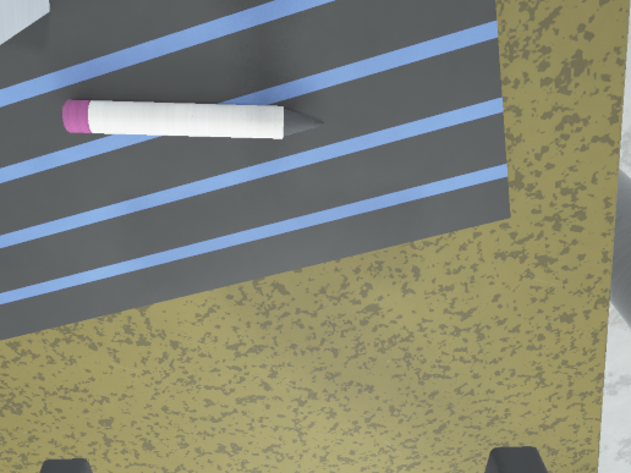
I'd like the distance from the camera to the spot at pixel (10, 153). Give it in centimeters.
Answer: About 25.5 centimetres from the camera.
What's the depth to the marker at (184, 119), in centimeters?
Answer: 23.9 centimetres.
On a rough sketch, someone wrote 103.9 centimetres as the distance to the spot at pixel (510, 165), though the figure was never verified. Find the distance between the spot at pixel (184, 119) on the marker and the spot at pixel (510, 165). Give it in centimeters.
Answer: 14.9 centimetres or so.
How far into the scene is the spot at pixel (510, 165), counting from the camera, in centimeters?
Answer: Its depth is about 27.5 centimetres.
